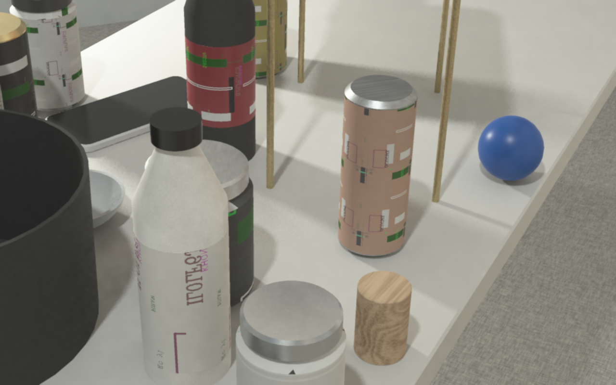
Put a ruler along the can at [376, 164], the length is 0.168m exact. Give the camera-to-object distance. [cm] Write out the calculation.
Physical size ≈ 16.8 cm (as stated)
Endpoints: (366, 256), (382, 75)
Apparent size = √((382 − 366)² + (256 − 75)²) = 182 px
Focal length ≈ 1000 px
Distance from the camera = focal length × physical size ÷ apparent size = 1000 × 16.8 ÷ 182 = 92.3 cm
